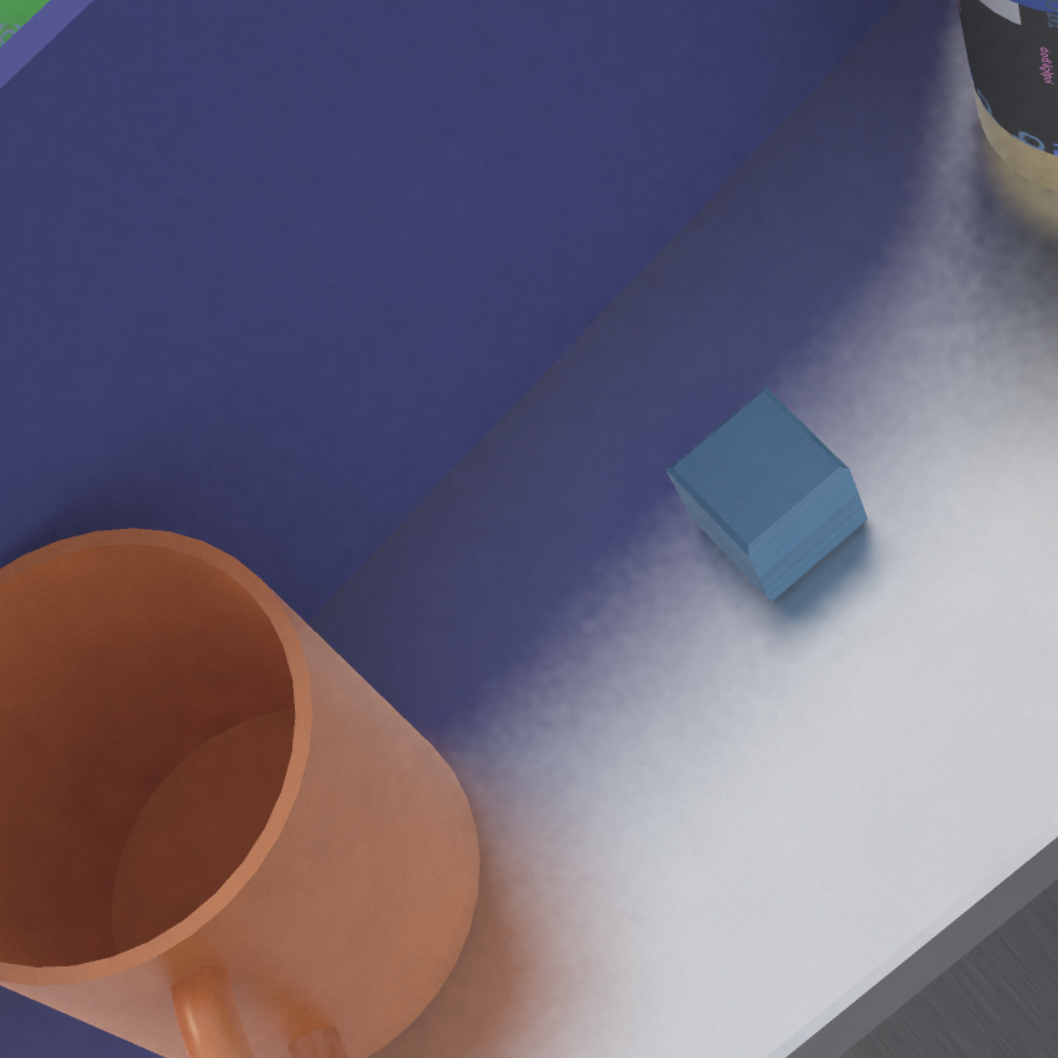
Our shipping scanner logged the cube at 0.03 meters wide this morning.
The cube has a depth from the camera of 0.43 meters.
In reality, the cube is 0.03 meters wide.
